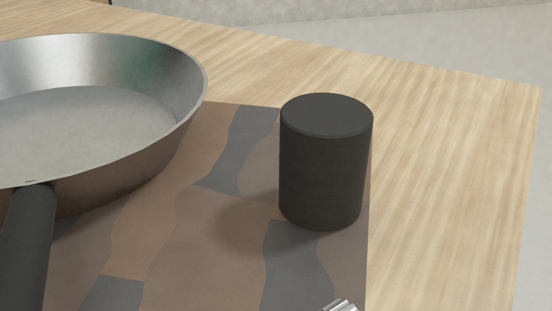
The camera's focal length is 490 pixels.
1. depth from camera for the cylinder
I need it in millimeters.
~264 millimetres.
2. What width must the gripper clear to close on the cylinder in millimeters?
~50 millimetres.
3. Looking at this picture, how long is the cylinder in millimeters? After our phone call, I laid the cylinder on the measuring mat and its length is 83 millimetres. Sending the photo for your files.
83 millimetres.
